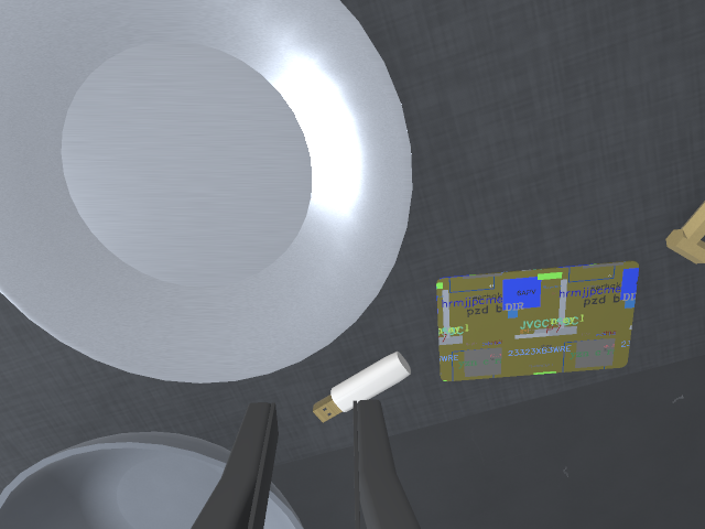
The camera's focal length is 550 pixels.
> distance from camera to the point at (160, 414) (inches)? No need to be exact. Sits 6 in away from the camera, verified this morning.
6 in
